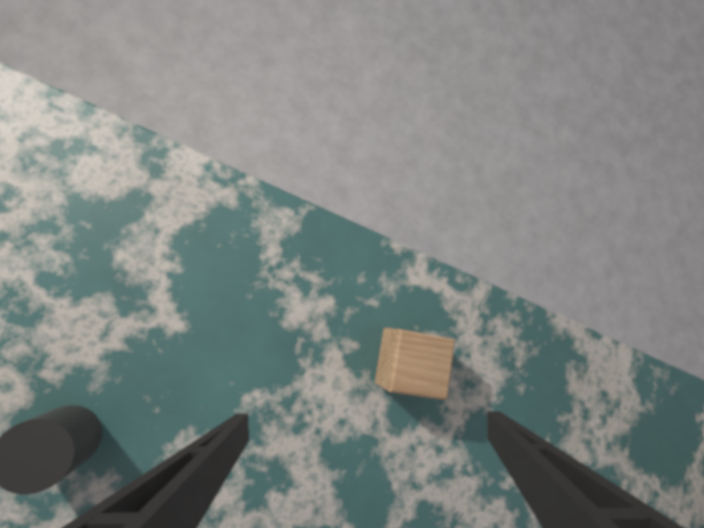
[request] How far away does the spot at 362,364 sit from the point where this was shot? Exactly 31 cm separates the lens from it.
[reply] No need to estimate: it's 31 cm.
